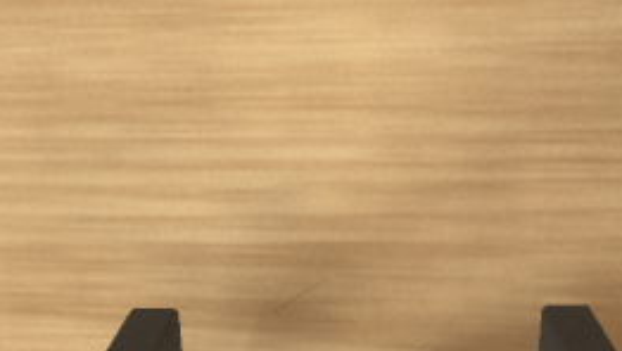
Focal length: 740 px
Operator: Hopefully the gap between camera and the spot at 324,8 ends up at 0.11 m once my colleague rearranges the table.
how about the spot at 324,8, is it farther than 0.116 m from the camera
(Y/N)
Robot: Y.
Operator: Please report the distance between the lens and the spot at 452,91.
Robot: It's roughly 0.141 m from the lens.
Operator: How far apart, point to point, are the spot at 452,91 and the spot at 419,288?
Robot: The distance is about 0.04 m.
